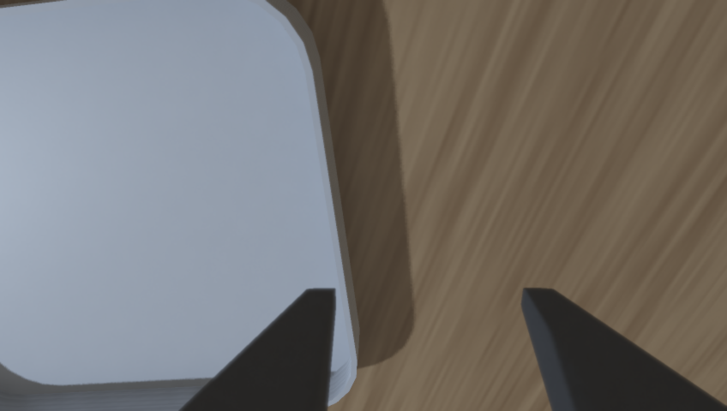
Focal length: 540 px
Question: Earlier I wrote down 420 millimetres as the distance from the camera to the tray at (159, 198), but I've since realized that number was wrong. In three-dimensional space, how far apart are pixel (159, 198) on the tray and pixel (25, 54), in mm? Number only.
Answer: 67

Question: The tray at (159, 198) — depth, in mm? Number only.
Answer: 211

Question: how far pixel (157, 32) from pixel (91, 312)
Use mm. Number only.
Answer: 130

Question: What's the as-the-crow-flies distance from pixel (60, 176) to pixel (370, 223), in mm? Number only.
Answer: 122

